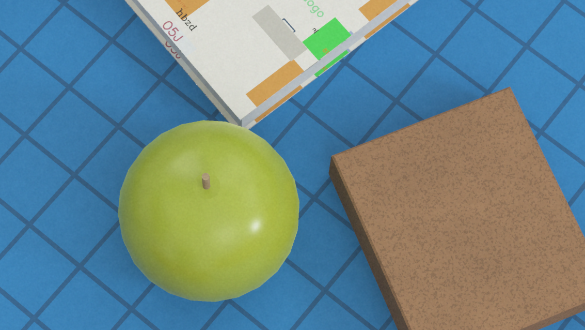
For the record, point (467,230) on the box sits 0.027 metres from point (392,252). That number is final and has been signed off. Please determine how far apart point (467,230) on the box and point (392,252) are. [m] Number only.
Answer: 0.027
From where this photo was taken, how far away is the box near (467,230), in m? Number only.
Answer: 0.504
